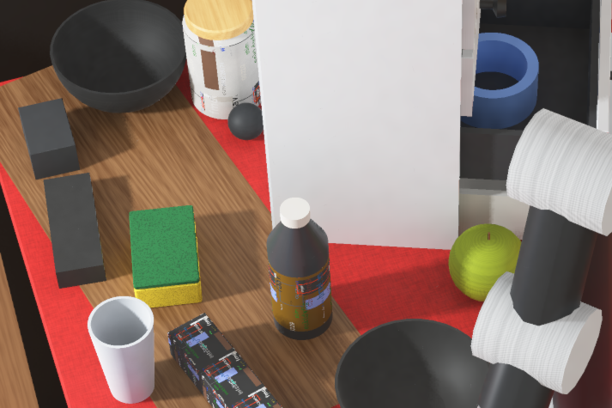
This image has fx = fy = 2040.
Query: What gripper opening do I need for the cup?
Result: ~0.06 meters.
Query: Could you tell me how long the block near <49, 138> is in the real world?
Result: ~0.09 meters.
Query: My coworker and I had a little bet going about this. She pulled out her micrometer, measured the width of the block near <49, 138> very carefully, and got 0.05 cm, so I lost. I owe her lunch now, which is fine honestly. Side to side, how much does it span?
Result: 0.05 cm can't be right. It looks like about 0.05 meters.
